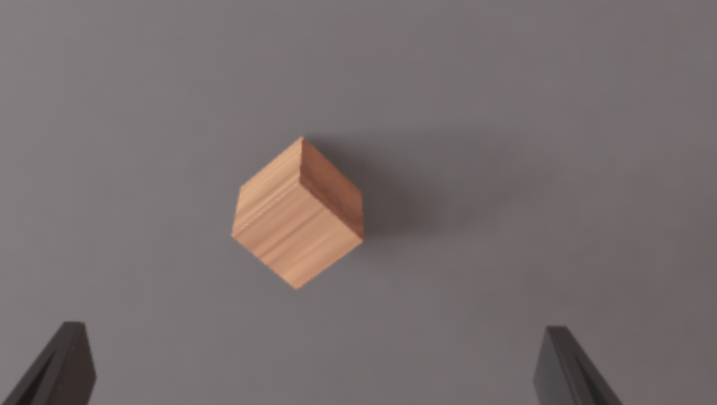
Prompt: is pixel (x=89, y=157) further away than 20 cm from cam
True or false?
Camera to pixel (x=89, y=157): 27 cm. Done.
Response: true

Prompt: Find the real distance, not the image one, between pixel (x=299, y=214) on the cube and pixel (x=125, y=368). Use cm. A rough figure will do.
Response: approx. 14 cm

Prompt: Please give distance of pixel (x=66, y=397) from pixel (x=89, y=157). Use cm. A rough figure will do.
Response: approx. 13 cm

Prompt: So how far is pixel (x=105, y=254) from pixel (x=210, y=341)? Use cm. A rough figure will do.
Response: approx. 6 cm

